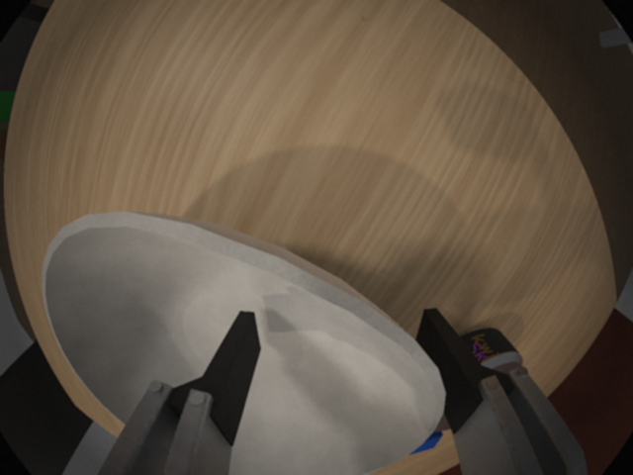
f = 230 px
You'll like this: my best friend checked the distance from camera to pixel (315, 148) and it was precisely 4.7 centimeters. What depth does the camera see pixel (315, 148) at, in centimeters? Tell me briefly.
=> According to the information above, 4.7 centimeters.
